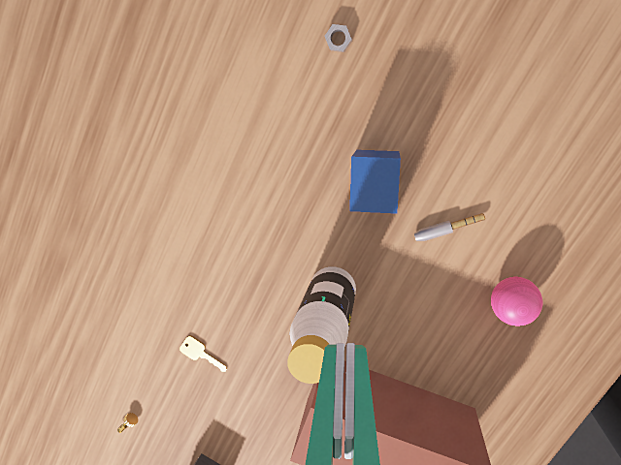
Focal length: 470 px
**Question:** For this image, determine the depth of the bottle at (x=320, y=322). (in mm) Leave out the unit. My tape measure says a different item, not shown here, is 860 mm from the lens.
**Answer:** 342

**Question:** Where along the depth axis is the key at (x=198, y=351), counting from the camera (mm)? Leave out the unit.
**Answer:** 488

